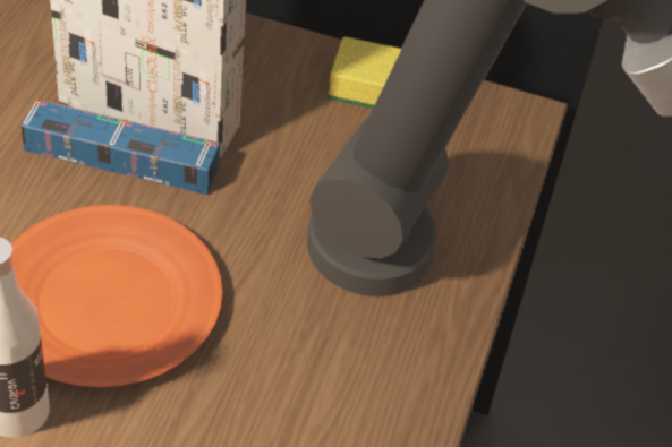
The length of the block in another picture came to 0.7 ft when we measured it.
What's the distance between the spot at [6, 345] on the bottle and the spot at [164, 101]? approx. 1.3 ft
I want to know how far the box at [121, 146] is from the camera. approx. 4.9 ft
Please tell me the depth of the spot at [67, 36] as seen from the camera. approx. 5 ft
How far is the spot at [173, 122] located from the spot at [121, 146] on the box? approx. 0.2 ft
